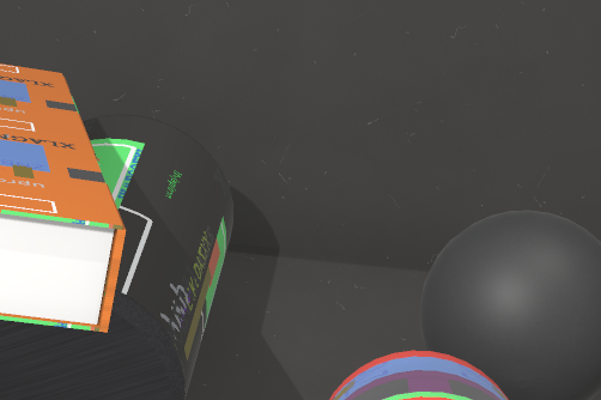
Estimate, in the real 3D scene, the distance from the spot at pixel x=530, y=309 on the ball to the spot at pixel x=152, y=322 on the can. Straight line: 12 cm.
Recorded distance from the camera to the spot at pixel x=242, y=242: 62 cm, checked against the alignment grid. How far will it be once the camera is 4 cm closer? It works out to 58 cm.
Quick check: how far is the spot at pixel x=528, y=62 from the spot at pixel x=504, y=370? 18.2 cm
